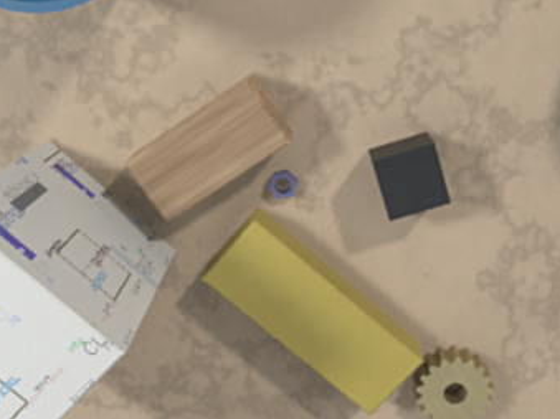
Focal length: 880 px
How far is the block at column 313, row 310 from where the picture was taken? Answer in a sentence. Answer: It's roughly 328 millimetres from the lens.
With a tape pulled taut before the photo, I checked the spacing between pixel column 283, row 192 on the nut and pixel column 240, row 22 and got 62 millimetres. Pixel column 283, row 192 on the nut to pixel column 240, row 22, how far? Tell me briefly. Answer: Based on your figure, 62 millimetres.
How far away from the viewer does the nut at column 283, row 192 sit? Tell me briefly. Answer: Depth: 321 millimetres.
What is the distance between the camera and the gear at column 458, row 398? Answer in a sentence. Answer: It's 334 millimetres away.
